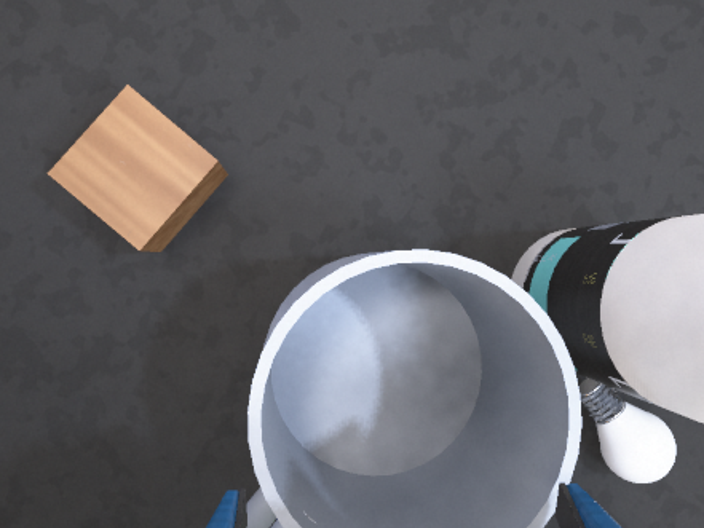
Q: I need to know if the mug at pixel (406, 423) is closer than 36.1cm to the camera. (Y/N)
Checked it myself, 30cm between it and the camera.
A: Y
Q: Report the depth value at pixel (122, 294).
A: 29.5cm
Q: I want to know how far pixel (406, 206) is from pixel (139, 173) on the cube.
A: 11cm
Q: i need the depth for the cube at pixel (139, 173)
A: 25.4cm
